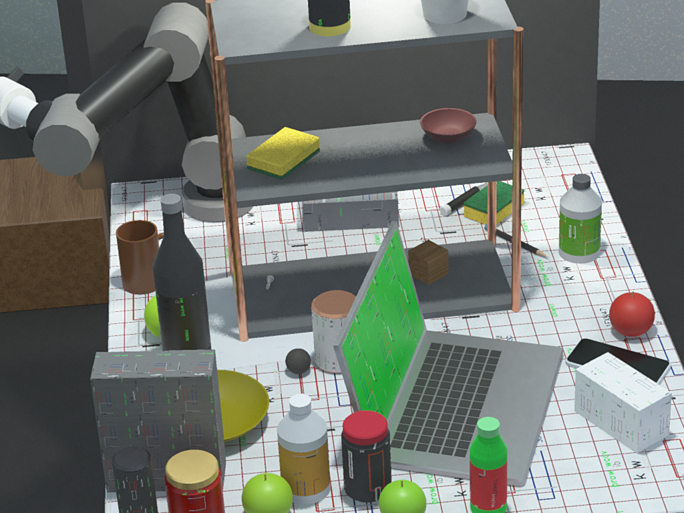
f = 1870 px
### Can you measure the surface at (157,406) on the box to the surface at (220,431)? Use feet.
0.4 feet

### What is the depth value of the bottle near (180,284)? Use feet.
9.2 feet

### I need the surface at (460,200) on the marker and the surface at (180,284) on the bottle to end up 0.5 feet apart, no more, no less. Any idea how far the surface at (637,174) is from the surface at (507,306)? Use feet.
6.7 feet

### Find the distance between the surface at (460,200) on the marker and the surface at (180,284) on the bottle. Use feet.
2.2 feet

